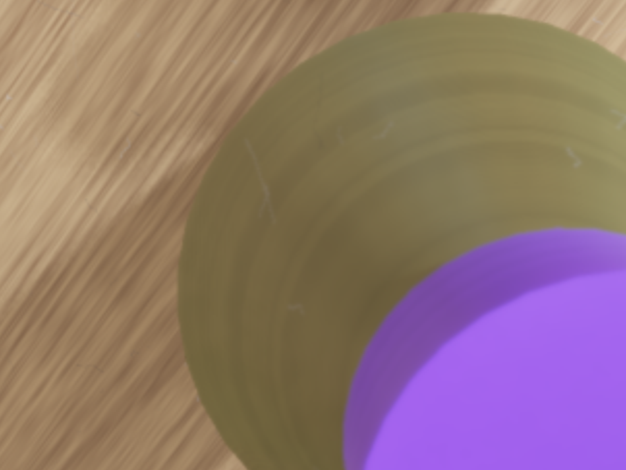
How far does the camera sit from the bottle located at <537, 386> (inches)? 1.9 inches
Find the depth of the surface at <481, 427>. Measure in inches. 1.9 inches
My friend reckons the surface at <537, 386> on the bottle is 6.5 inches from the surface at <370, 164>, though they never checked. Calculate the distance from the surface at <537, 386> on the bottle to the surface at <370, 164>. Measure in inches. 1.4 inches
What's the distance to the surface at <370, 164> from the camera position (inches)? 3.1 inches
